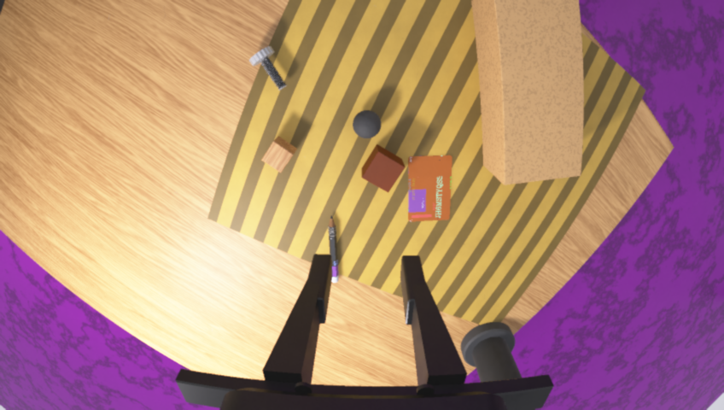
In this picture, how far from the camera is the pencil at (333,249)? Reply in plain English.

Seen from the camera, the pencil at (333,249) lies at a depth of 18.6 in.

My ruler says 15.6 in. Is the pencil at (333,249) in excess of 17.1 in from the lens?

nope

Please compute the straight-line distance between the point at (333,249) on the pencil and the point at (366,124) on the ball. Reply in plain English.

Measured point to point, the point at (333,249) on the pencil and the point at (366,124) on the ball are 5.7 in apart.

